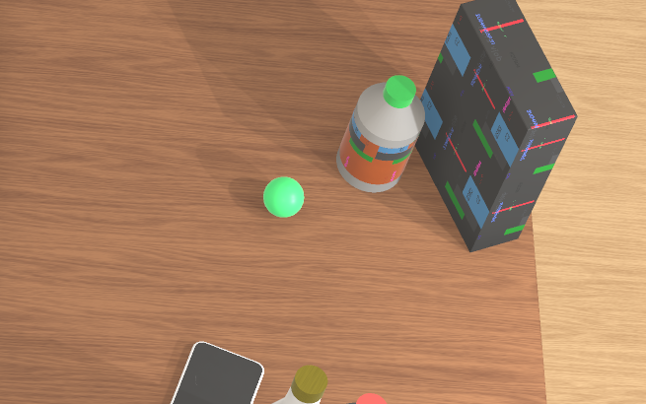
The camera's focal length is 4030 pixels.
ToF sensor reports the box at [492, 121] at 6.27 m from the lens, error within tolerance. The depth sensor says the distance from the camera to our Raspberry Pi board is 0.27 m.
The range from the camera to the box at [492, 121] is 6.27 m.
